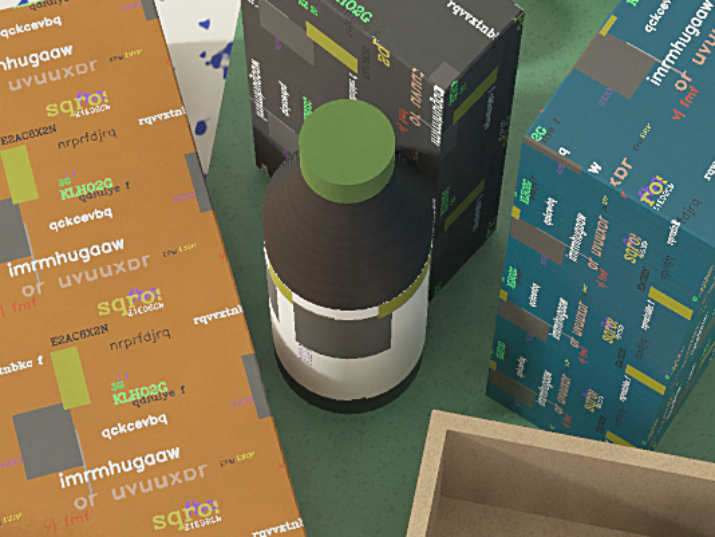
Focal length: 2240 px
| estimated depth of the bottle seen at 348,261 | 28.5 inches |
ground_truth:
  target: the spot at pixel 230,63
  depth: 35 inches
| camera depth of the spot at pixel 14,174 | 31.9 inches |
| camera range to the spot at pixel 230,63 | 35 inches |
